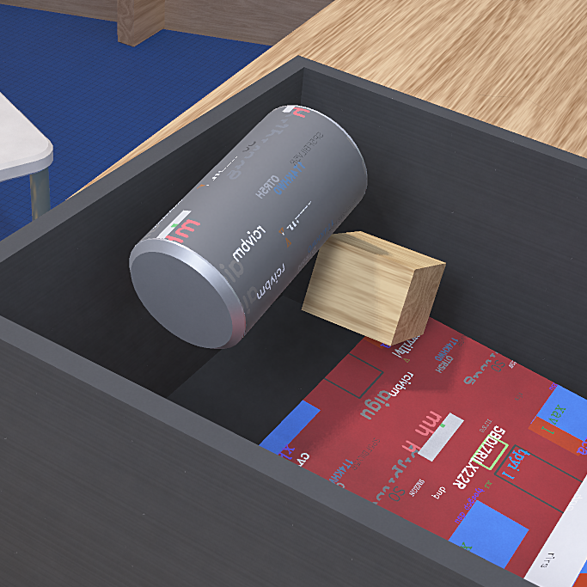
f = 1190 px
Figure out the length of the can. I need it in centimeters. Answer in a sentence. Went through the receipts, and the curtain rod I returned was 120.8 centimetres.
The true length of the can, not its pixel size, is 13.3 centimetres.
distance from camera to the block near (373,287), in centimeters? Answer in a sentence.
The distance between the lens and the block near (373,287) is 61.3 centimetres.
